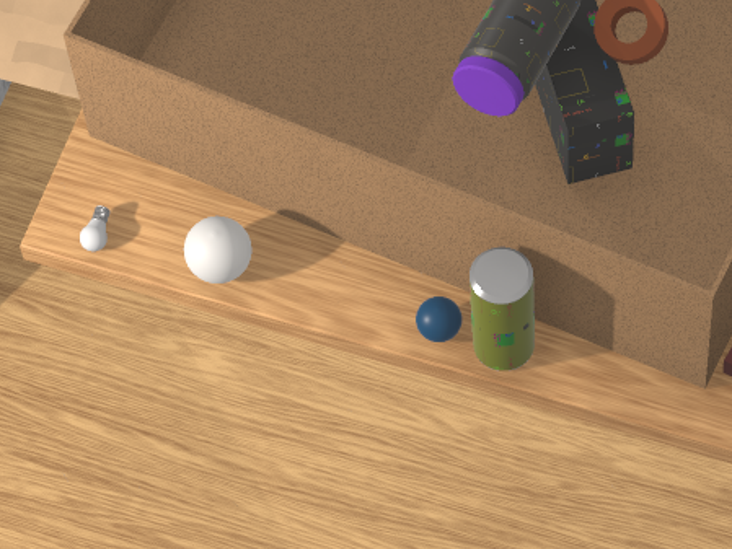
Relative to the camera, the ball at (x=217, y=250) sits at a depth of 277 cm.
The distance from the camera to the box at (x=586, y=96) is 277 cm.
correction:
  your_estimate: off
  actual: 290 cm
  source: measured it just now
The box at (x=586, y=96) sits 290 cm from the camera.
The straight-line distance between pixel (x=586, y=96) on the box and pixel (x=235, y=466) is 88 cm.
